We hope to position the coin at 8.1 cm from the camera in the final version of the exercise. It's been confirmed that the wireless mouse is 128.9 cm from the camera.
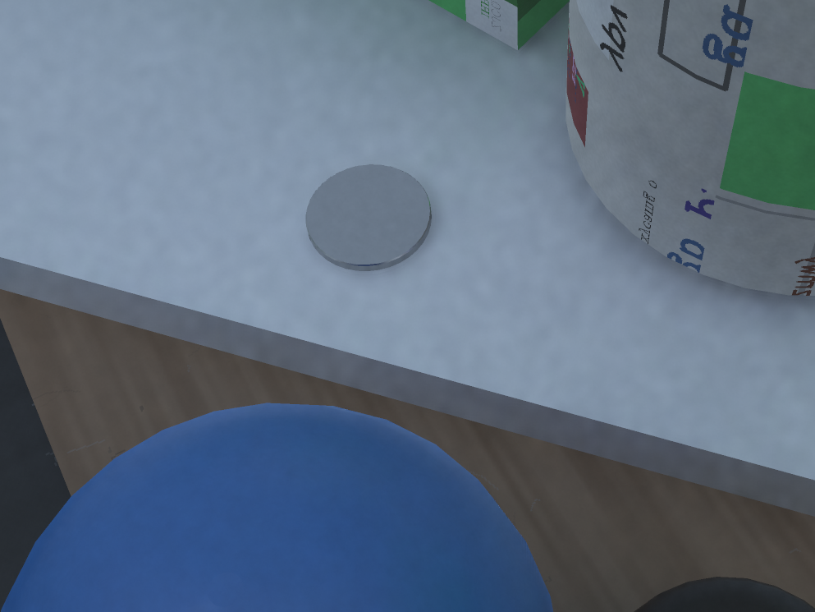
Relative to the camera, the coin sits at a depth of 22.6 cm.
